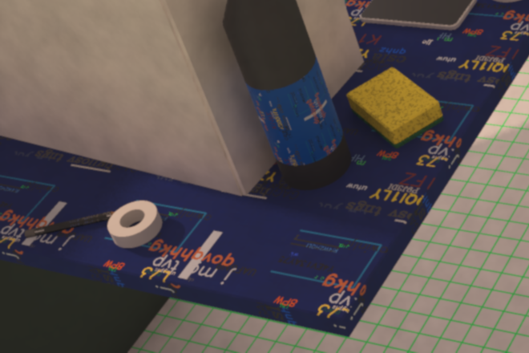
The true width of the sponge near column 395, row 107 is 0.08 meters.
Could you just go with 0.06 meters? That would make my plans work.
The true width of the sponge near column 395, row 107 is 0.08 meters.
